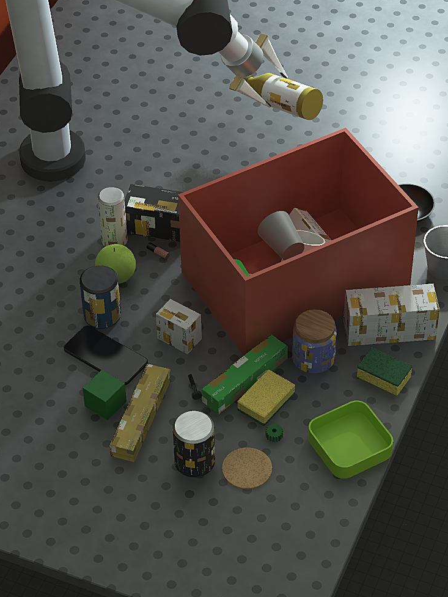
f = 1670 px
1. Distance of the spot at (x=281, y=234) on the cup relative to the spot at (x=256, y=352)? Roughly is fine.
About 0.2m.
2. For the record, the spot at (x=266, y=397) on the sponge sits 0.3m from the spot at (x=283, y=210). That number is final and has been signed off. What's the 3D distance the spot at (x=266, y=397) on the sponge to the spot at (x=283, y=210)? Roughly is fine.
0.3m.
